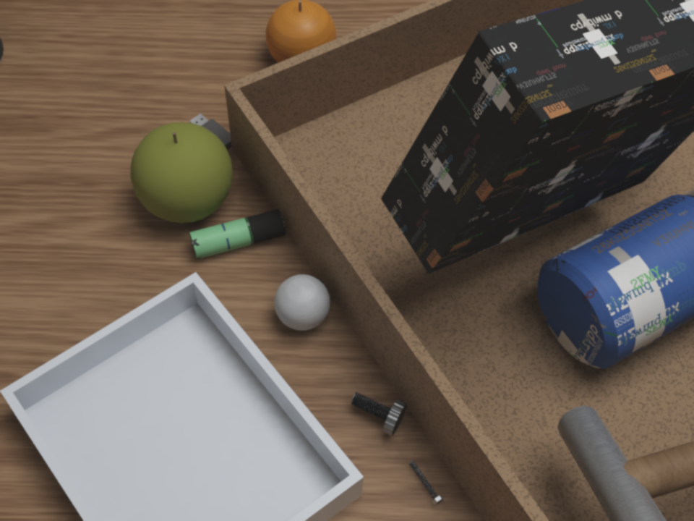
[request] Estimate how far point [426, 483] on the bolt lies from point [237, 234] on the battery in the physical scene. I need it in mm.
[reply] roughly 232 millimetres
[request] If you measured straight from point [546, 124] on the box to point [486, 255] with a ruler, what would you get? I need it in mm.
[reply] roughly 255 millimetres
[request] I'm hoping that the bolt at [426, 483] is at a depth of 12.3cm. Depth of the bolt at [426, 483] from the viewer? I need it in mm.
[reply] roughly 650 millimetres
